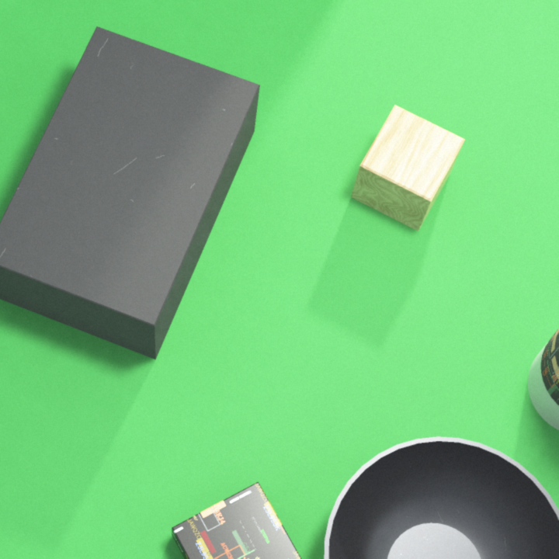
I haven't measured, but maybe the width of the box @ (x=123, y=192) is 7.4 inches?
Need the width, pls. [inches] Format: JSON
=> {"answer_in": 5.7}
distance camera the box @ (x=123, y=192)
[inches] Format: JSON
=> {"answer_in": 40.2}
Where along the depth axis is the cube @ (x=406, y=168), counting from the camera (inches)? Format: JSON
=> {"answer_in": 41.4}
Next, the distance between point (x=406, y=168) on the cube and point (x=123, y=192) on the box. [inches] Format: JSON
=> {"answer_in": 8.4}
